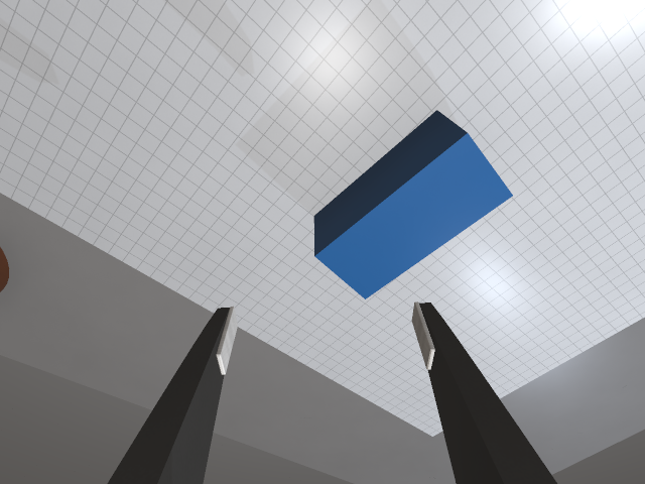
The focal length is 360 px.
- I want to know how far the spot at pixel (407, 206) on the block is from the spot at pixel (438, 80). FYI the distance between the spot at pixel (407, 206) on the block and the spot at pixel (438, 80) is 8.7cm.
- 8.7cm.
